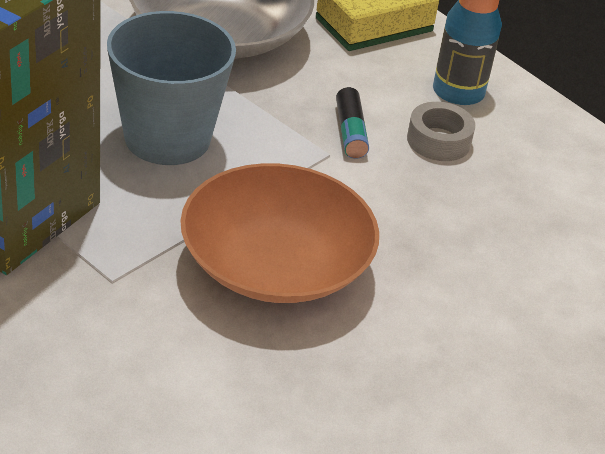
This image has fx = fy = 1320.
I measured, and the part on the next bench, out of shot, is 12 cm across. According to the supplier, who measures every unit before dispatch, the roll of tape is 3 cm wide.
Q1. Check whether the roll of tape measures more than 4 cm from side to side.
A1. No.

